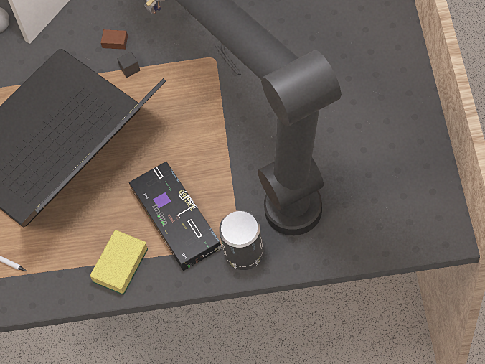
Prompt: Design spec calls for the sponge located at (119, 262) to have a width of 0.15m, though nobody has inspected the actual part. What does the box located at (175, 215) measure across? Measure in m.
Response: Around 0.09m.

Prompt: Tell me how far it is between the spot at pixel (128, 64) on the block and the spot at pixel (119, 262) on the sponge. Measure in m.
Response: Around 0.44m.

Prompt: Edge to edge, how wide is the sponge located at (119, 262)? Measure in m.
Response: Around 0.07m.

